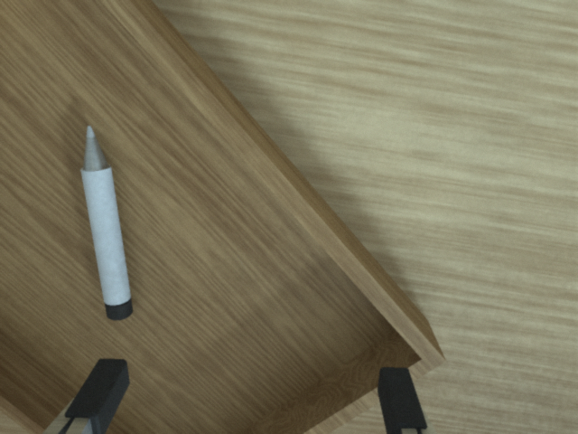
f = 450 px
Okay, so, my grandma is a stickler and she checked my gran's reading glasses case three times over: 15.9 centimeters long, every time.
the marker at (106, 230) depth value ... 19.8 centimeters
